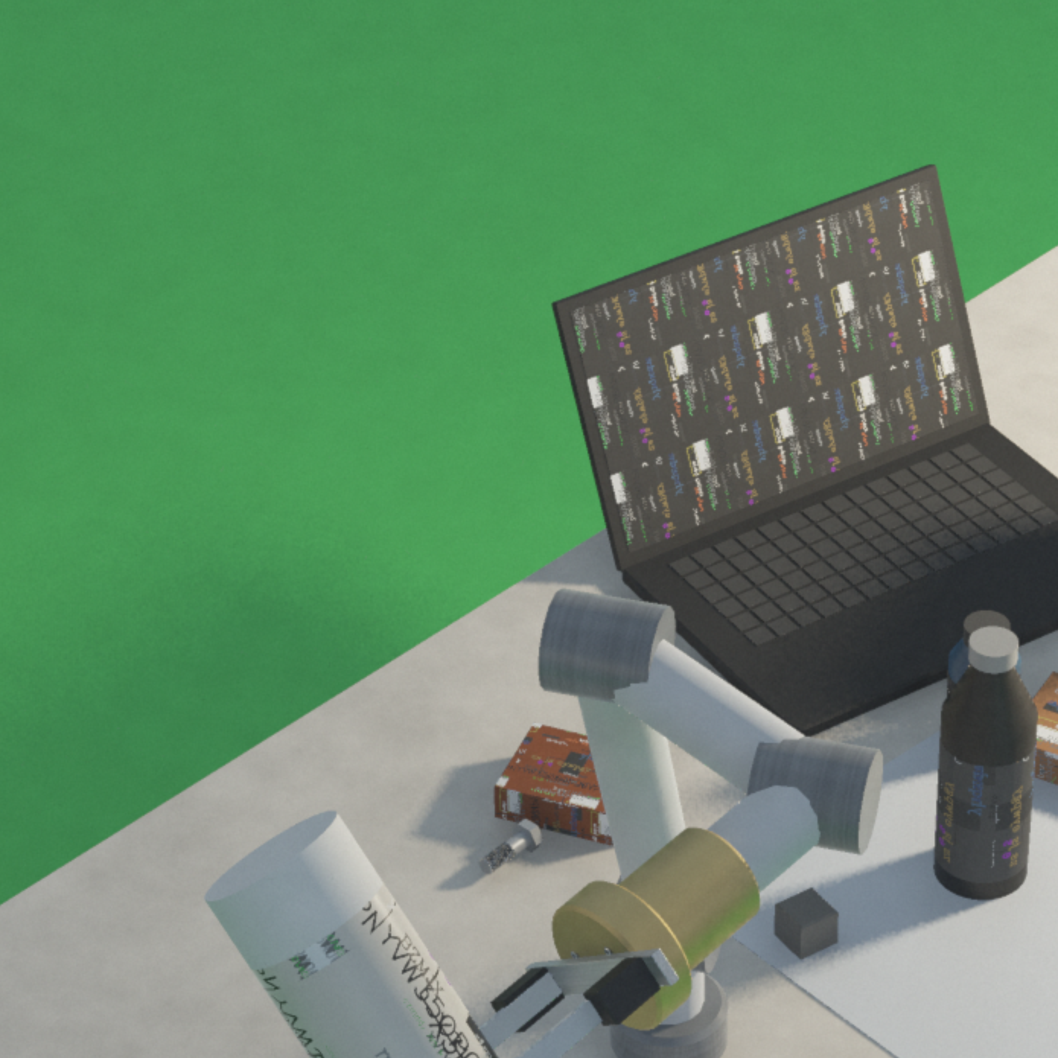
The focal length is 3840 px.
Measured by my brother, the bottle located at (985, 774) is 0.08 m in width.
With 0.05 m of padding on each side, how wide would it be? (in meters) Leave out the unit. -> 0.18
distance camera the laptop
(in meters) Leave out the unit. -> 3.81
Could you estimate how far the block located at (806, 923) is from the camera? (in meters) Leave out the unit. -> 3.29
